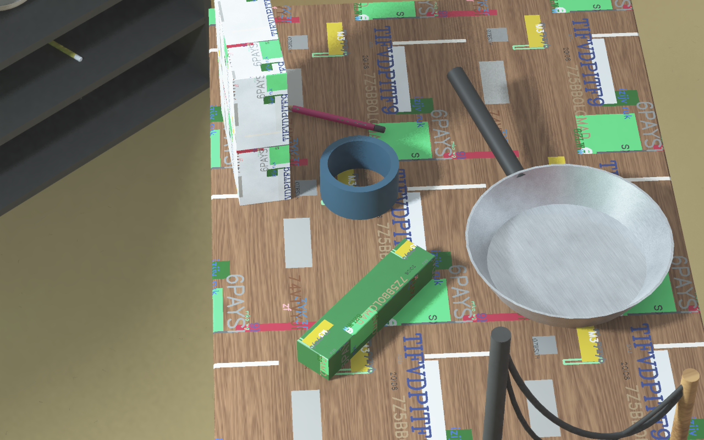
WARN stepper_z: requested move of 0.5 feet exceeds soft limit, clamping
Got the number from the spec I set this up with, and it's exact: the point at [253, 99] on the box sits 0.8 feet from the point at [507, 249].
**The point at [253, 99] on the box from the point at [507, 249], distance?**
I'll go with the given 0.8 feet.

